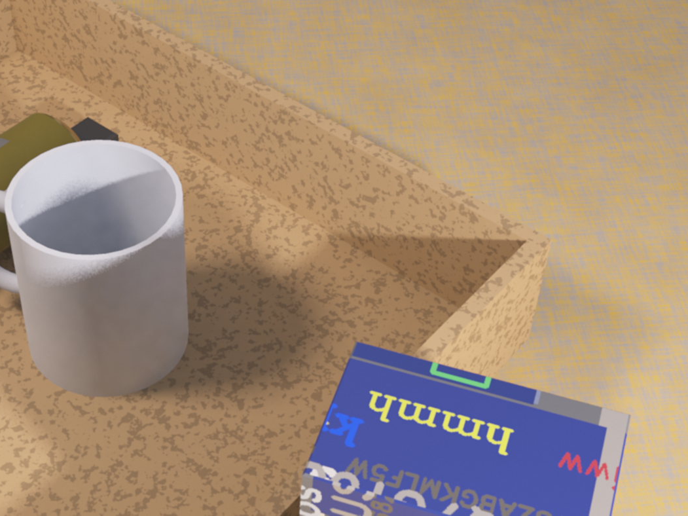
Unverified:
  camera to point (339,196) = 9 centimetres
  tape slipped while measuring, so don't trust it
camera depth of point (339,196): 73 centimetres.
